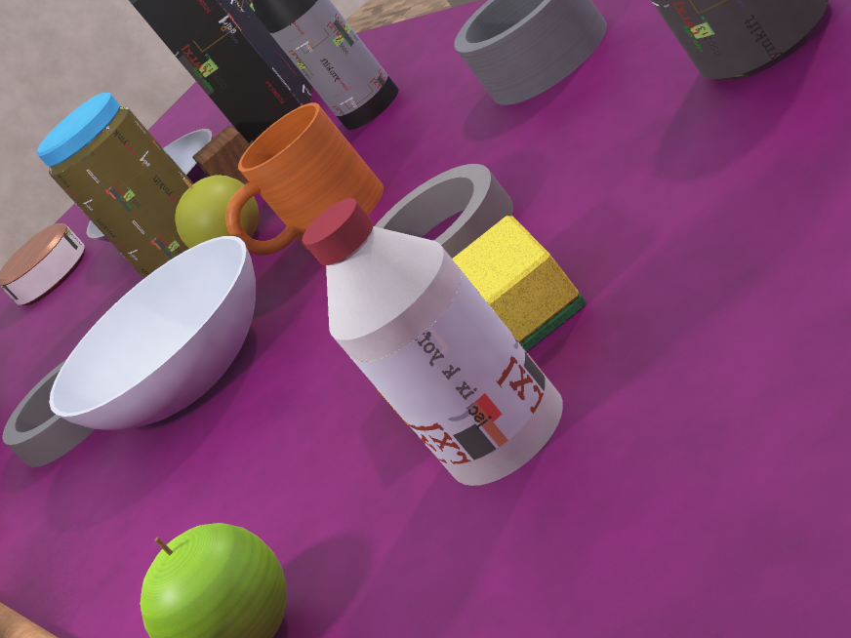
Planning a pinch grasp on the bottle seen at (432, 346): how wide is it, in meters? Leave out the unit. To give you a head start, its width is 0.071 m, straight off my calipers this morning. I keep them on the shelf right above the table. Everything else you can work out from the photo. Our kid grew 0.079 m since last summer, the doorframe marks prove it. 0.071
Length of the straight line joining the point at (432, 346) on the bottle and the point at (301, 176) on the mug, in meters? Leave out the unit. 0.44
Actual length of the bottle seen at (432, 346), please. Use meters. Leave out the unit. 0.167
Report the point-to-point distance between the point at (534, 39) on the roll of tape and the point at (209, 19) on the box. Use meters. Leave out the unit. 0.426
